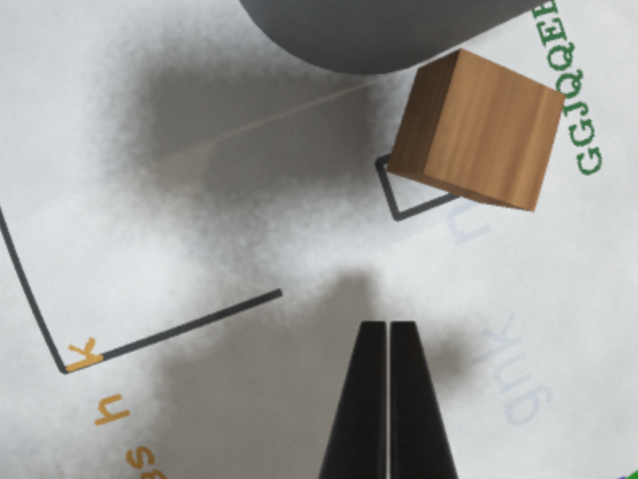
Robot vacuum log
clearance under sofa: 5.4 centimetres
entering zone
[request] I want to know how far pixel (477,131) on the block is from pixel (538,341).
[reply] 9.5 centimetres
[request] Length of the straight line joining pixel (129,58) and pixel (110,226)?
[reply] 5.2 centimetres
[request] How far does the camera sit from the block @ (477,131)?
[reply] 14.2 centimetres
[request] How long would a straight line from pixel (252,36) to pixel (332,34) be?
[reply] 4.6 centimetres
